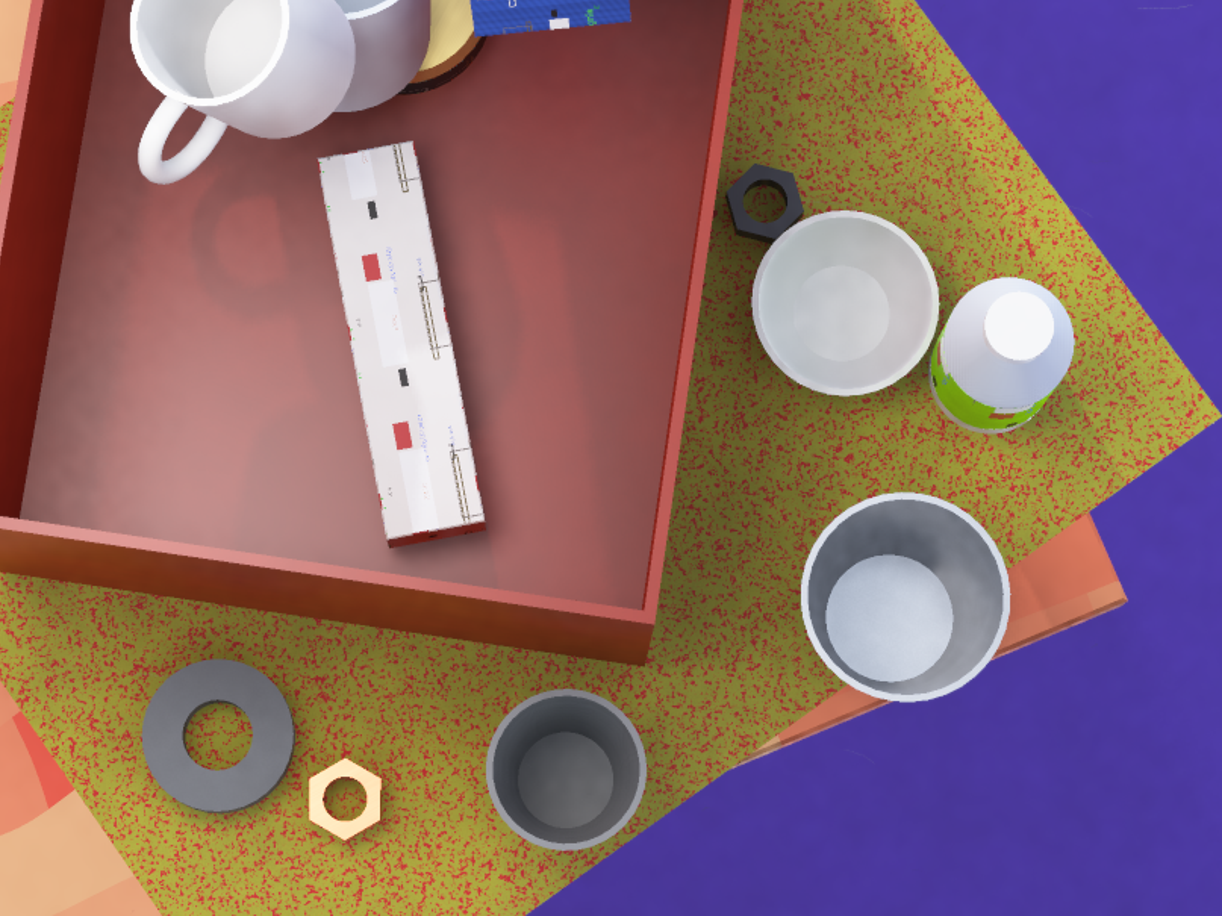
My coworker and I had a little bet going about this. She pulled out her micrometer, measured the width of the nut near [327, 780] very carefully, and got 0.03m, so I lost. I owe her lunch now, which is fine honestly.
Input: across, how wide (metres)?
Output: 0.03m
